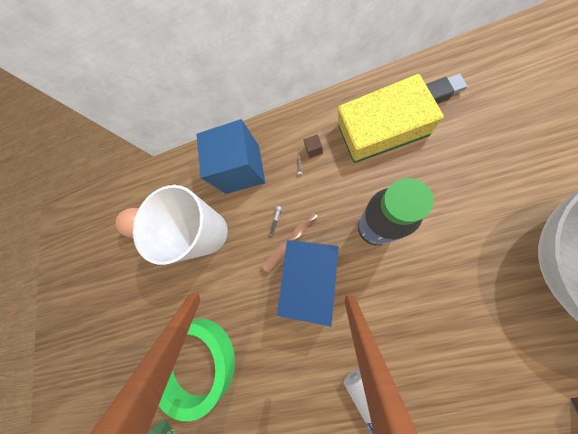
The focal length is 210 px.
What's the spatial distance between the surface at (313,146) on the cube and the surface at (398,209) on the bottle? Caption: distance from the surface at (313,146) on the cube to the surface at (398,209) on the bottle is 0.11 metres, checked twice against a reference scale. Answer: 0.11 metres.
